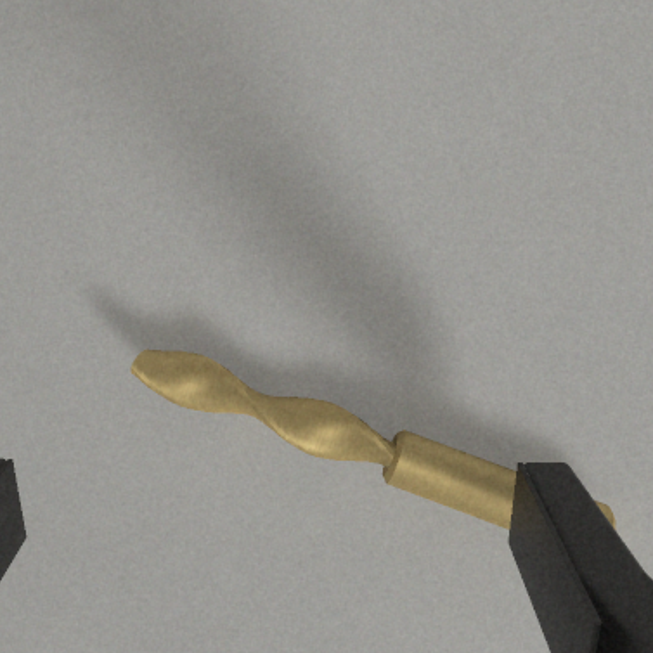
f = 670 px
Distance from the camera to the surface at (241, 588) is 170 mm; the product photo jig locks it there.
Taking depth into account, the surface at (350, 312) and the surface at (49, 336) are 75 mm apart.
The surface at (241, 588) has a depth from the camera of 170 mm.
